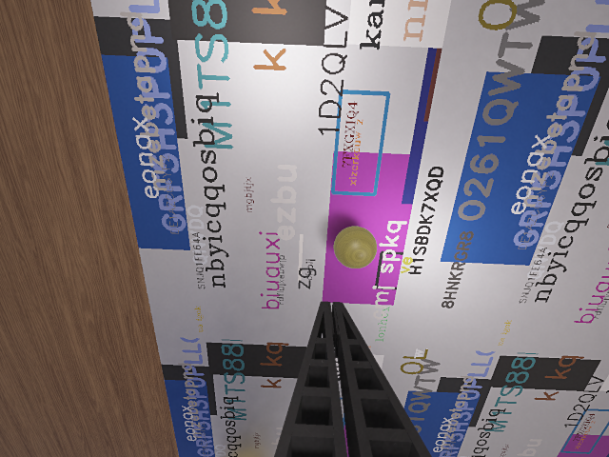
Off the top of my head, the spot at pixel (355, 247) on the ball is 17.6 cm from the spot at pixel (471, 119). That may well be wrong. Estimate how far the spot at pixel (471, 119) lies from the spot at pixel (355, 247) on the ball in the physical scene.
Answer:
About 16.1 cm, straight-line.
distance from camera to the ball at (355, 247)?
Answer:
About 21.2 cm.
